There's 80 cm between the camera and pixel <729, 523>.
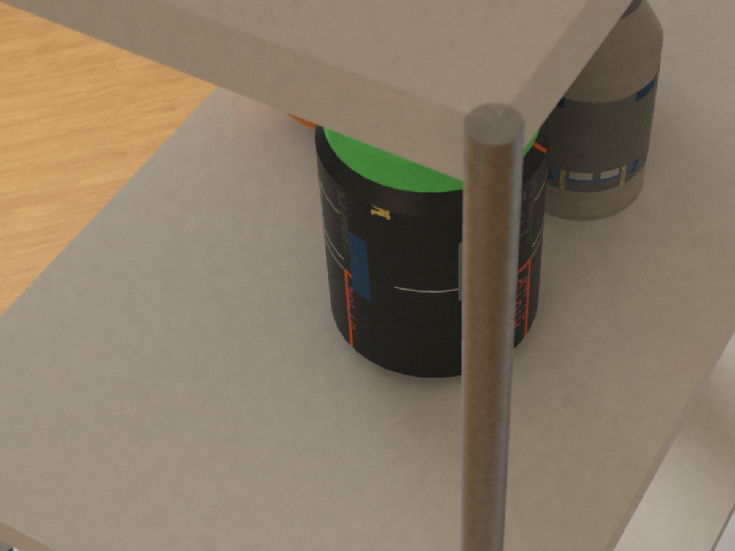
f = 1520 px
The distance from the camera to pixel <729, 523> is 80 cm.
